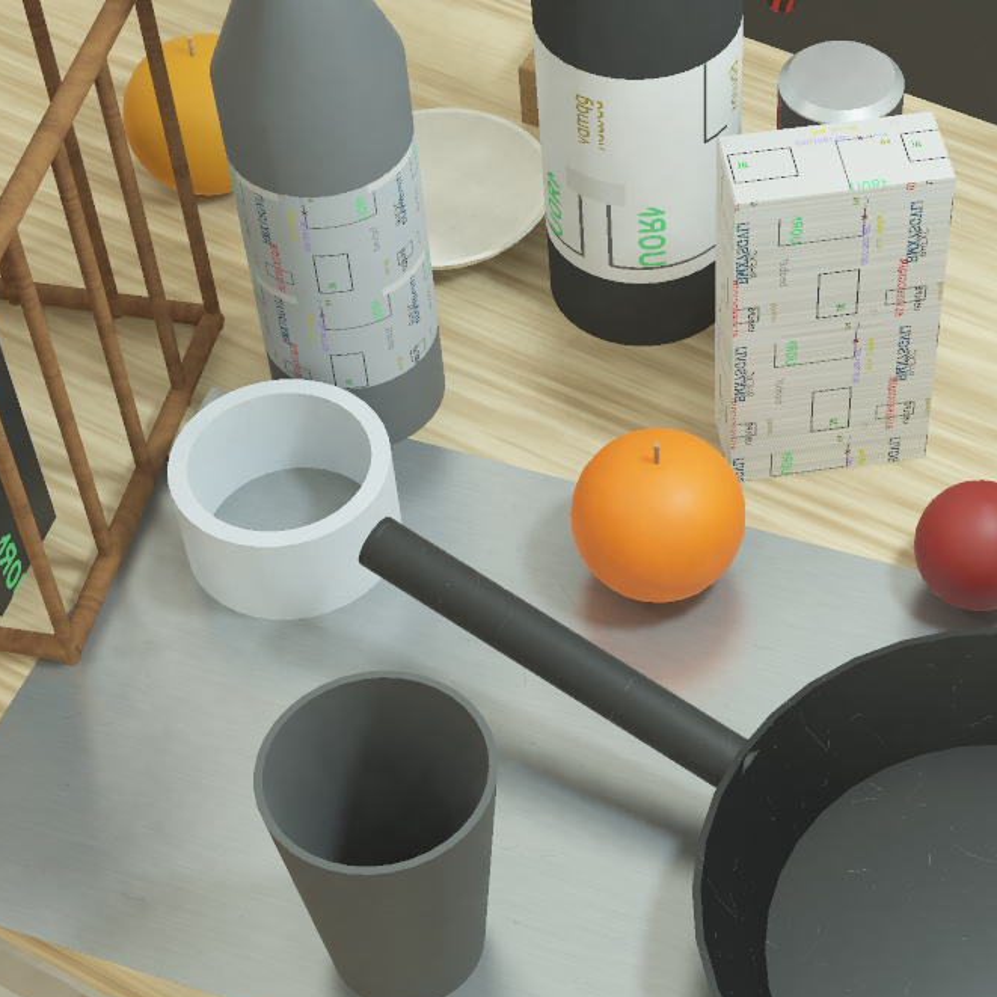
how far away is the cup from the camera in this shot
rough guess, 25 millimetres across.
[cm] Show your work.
Real size ≈ 7.8 cm
Edge pixels: (269, 829), (490, 846)
Apparent size = √((490 - 269)² + (846 - 829)²) = 222 px
Focal length ≈ 2380 px
Depth = focal length × real size / apparent size = 2380 × 7.8 / 222 = 83.6 cm
